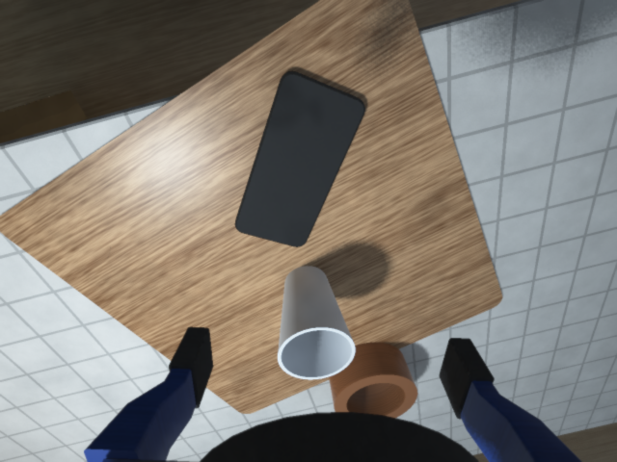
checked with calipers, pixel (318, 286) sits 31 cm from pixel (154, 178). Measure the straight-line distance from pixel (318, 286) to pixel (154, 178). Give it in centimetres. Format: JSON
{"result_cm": 31}
